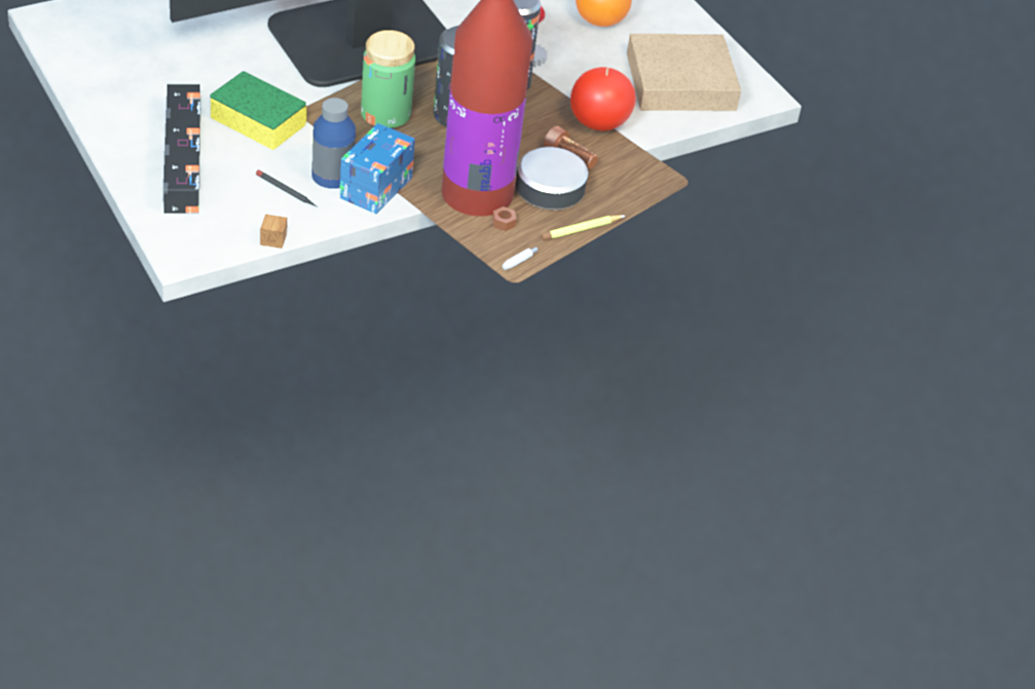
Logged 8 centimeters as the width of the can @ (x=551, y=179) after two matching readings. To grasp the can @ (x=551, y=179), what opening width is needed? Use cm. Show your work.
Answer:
Actual size = 8.0 cm (given)
No estimate is needed, so the answer is 8.0 cm.
